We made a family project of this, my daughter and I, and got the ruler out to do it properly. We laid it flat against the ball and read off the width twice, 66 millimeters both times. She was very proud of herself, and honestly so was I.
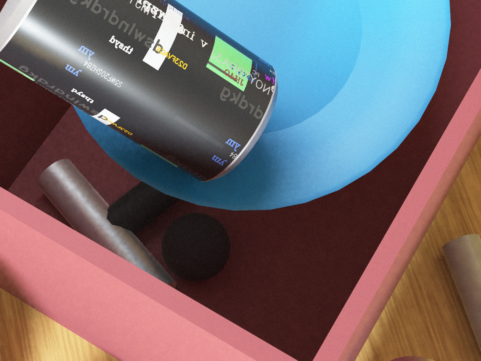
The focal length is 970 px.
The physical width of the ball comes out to 66 millimeters.
